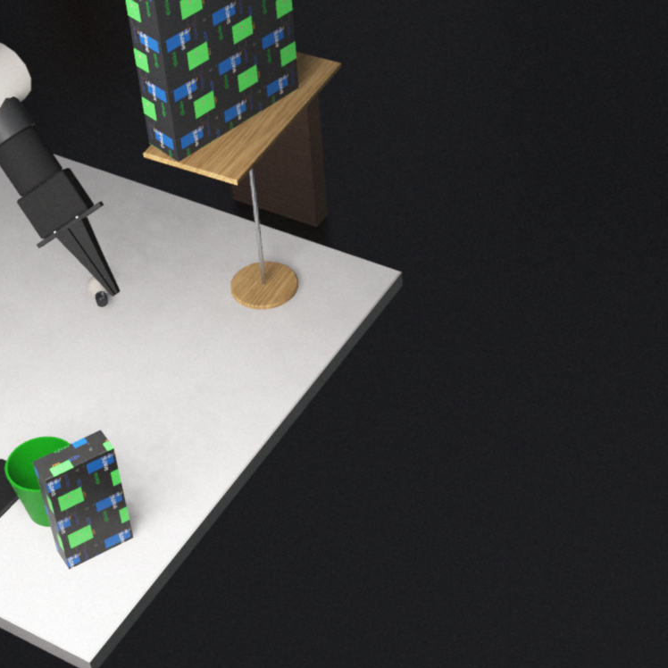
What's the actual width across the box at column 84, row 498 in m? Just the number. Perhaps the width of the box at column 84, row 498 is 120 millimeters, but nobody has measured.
0.1
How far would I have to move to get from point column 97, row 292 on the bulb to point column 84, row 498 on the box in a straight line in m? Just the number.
0.47
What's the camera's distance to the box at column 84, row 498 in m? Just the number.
1.98
